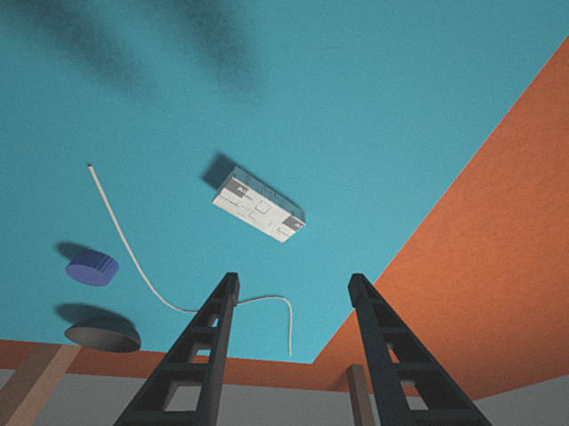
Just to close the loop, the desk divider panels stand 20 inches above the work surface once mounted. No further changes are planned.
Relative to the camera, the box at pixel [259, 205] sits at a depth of 9 inches.
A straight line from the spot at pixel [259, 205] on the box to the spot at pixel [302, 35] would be 5 inches long.
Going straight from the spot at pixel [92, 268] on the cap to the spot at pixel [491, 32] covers 18 inches.
